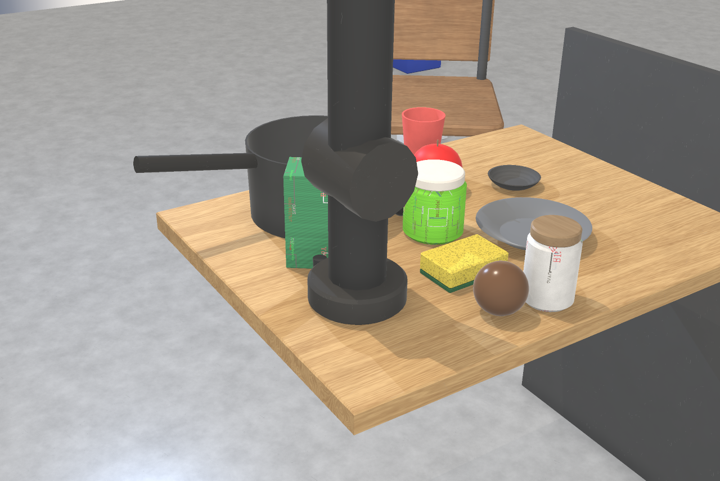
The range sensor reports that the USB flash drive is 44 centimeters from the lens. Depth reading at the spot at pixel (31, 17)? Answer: 498.4 centimeters.
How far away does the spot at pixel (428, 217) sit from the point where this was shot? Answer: 119.3 centimeters.
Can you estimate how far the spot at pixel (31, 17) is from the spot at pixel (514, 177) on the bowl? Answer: 431.5 centimeters.
